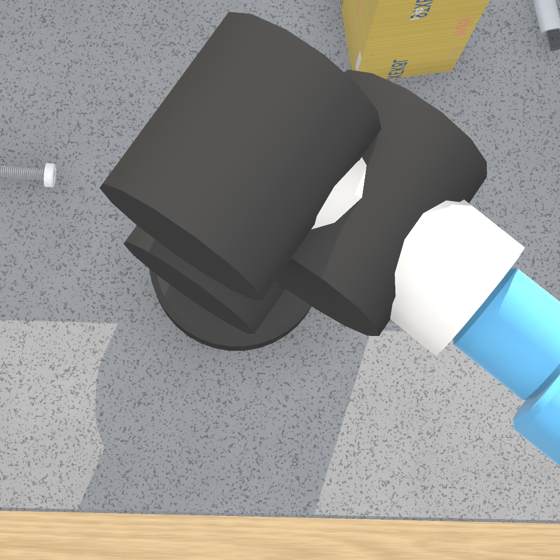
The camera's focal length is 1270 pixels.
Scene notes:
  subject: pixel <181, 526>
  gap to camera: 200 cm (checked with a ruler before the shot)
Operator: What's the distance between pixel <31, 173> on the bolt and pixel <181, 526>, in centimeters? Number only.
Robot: 108.3
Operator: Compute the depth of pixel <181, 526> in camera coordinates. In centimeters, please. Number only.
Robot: 200
